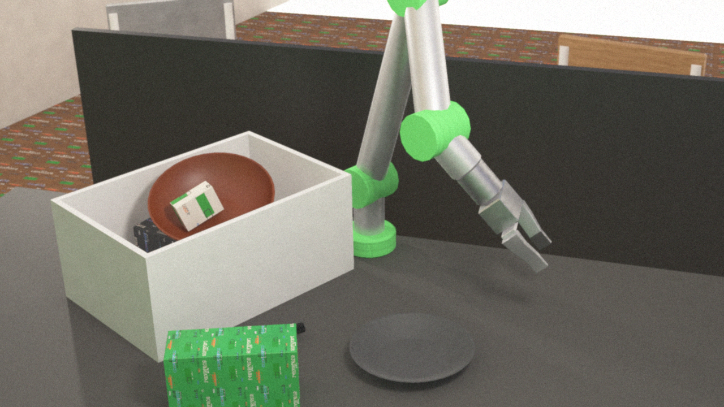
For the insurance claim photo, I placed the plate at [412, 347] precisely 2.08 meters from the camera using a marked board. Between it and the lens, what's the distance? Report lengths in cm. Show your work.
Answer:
Distance from the camera = 208.0 cm (as stated)
There's nothing to calculate: the depth is 208.0 cm.
